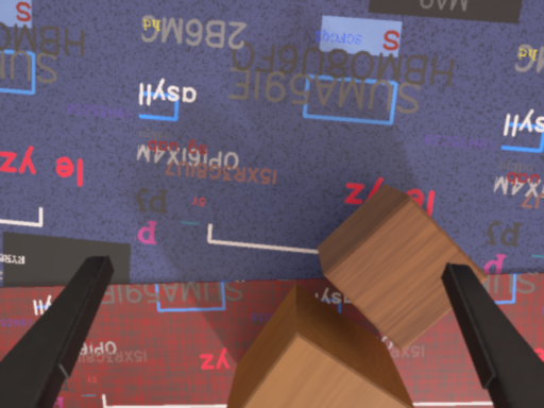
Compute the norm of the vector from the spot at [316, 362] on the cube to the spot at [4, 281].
About 7.2 inches.
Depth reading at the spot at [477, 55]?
About 7.9 inches.
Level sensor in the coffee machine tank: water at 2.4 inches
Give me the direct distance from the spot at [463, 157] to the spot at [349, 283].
About 3.8 inches.
